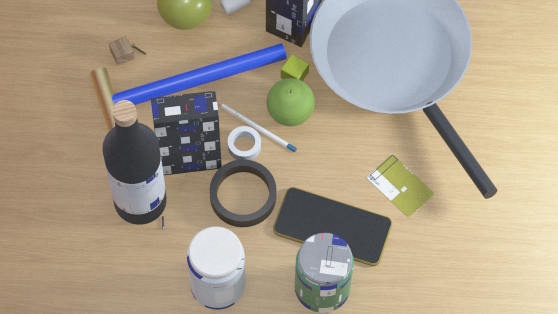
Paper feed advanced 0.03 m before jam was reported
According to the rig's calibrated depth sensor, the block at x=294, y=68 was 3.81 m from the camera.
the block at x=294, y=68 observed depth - 3.81 m.
